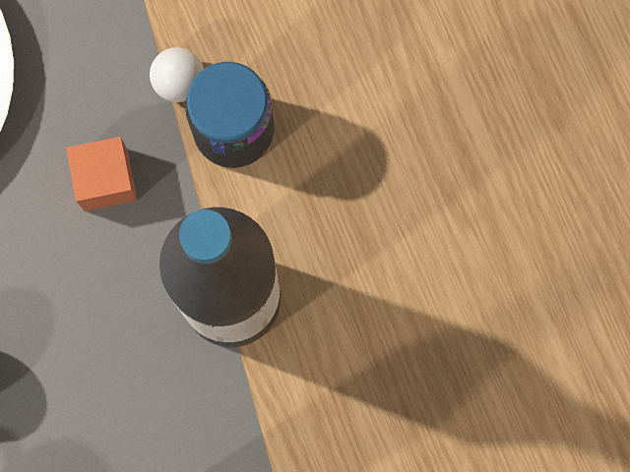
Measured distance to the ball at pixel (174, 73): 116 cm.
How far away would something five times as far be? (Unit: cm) That comes to 580 cm.
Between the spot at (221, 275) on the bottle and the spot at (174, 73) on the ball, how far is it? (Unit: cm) Measured in 3D, the distance from the spot at (174, 73) on the ball to the spot at (221, 275) on the bottle is 26.2 cm.
